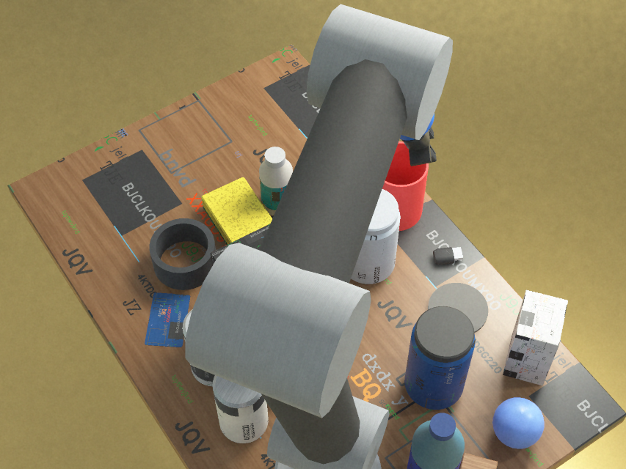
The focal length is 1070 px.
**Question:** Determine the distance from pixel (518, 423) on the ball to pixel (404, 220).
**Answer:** roughly 36.6 cm

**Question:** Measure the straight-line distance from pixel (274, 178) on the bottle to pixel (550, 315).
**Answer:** roughly 44.3 cm

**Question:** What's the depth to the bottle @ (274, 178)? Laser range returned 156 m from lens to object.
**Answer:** About 156 cm, going by the photo. Is 156 m a typo?

